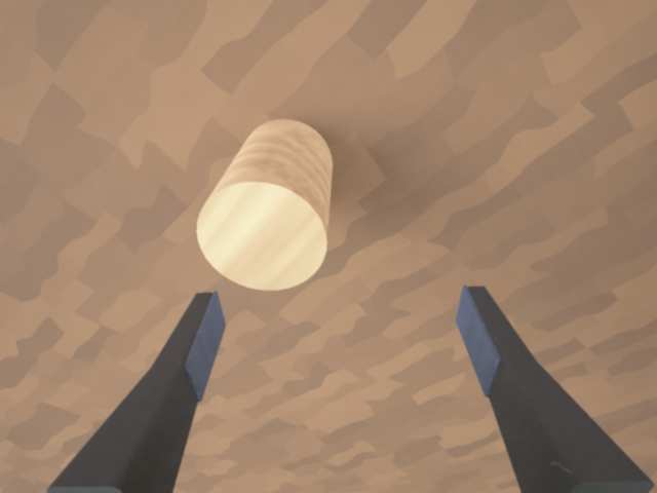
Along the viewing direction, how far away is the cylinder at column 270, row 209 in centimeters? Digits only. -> 9.3
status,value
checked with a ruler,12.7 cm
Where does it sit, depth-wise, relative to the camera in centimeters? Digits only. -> 12.7
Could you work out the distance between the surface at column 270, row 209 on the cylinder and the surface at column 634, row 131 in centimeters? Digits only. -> 17.8
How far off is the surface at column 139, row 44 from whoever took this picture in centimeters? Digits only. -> 16.4
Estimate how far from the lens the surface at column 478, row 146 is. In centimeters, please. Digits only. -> 18.4
